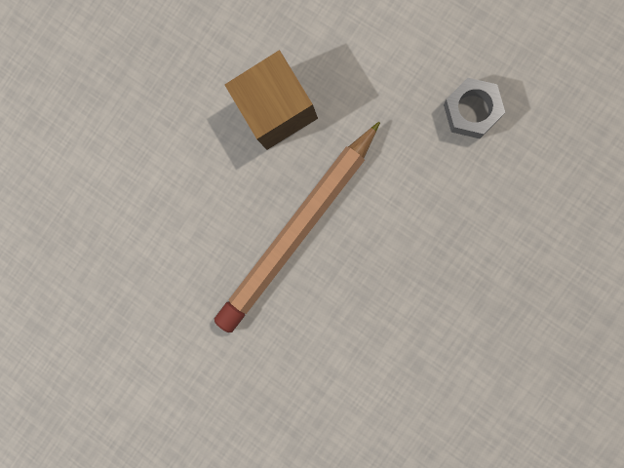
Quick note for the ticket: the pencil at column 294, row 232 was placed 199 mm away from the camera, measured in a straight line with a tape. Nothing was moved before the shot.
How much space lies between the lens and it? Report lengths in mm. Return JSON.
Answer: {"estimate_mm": 199}
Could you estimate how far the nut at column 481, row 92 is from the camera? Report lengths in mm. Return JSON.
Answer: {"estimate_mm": 197}
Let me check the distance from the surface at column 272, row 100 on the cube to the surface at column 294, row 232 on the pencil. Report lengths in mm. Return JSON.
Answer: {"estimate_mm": 39}
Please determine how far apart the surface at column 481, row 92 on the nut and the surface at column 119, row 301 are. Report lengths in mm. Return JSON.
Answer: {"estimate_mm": 126}
